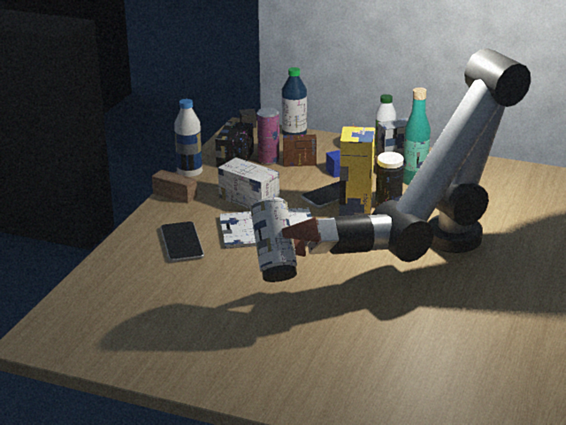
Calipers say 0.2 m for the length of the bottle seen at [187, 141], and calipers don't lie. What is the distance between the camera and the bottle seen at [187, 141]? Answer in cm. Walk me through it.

Physical size: about 20.0 cm (given)
Endpoints: (185, 99), (190, 175)
Apparent size = sqrt((190 - 185)^2 + (175 - 99)^2) = 76 px
Focal length: about 1080 px
Distance from the camera = focal length * physical size / apparent size = 1080 * 20.0 / 76 = 284.2 cm
